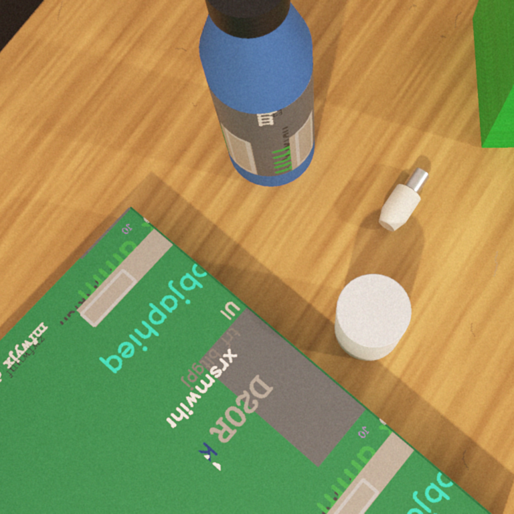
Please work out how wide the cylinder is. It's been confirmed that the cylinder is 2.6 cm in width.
2.6 cm
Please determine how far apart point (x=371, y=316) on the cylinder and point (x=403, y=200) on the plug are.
6.1 cm
